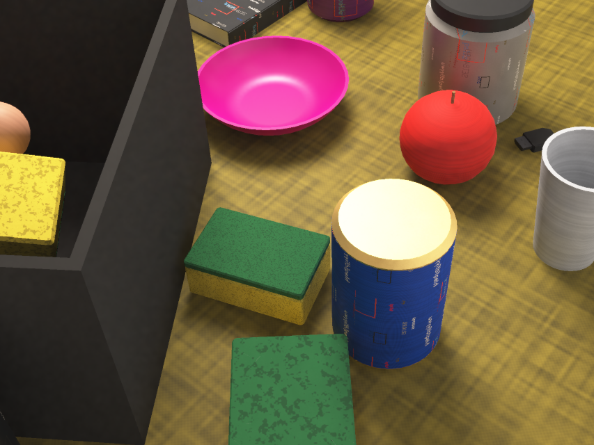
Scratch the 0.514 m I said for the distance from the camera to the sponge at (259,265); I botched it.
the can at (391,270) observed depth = 0.45 m
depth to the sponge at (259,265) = 0.547 m
